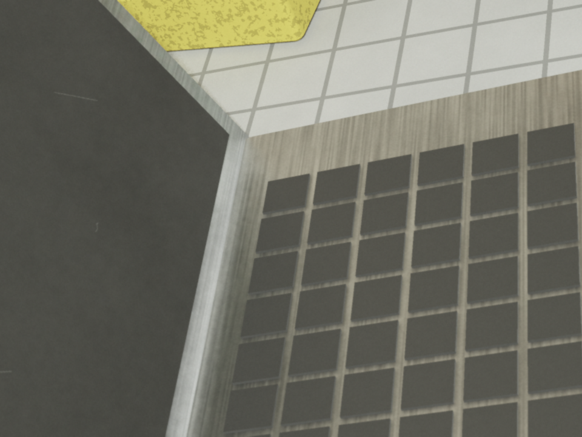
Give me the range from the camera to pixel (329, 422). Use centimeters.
42.8 centimetres from the camera.
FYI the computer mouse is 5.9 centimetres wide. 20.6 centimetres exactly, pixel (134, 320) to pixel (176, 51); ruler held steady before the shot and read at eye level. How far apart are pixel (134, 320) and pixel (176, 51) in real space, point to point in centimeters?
Straight line: 20.6 centimetres.
